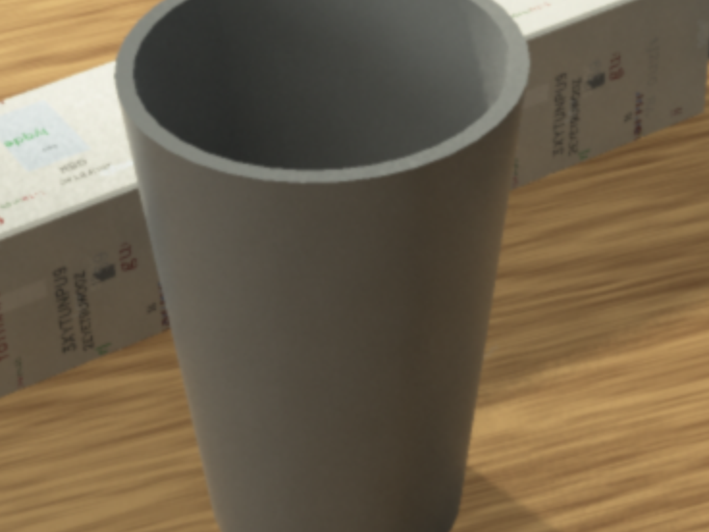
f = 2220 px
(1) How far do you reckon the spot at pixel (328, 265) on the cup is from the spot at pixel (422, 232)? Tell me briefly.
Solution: Looks like 15 millimetres.
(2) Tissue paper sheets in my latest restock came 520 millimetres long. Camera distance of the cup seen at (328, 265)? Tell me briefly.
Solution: About 336 millimetres from the camera.
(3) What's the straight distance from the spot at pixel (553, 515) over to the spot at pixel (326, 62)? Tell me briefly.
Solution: Somewhere around 92 millimetres.
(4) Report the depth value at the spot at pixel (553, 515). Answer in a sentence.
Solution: I'd say 403 millimetres.
